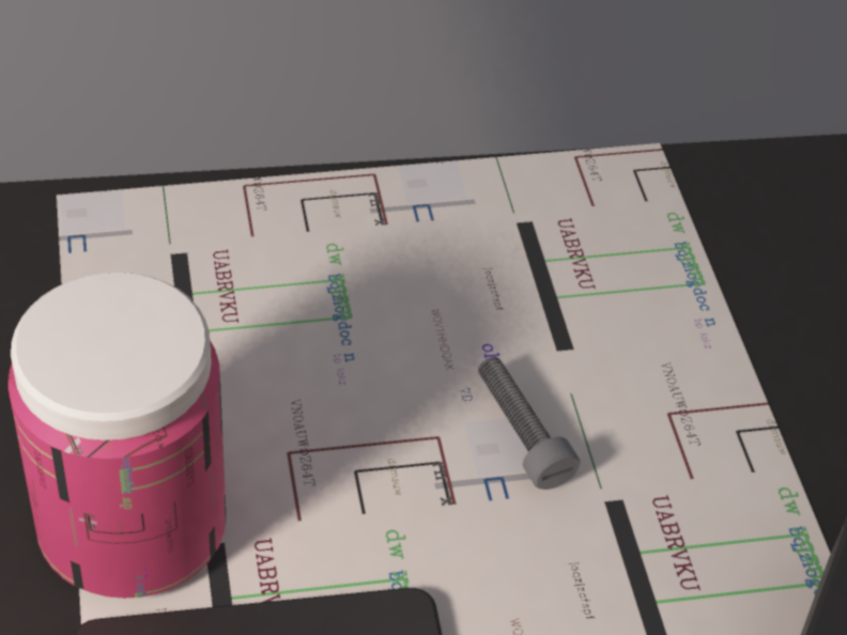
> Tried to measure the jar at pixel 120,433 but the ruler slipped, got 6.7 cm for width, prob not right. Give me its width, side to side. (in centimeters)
7.7
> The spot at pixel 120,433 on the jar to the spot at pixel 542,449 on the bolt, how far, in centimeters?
20.2
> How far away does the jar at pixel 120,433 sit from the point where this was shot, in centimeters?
60.1
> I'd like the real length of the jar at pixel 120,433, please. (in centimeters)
13.5
